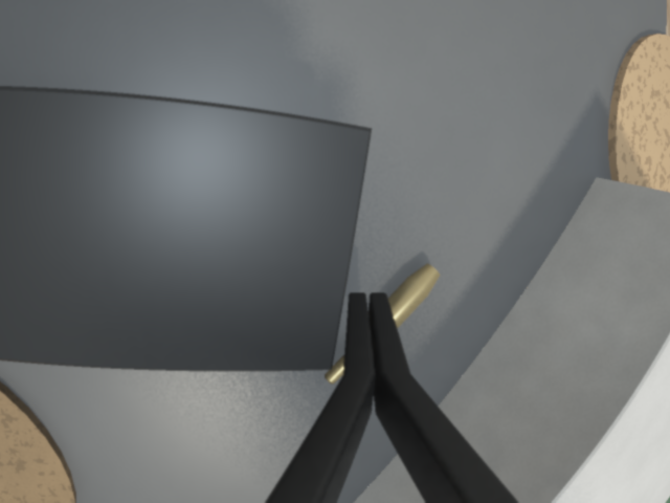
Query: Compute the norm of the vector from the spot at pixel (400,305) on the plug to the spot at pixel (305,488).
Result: Approx. 0.072 m.
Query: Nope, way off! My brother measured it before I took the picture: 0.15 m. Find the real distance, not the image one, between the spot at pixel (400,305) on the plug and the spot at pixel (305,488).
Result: 0.15 m.
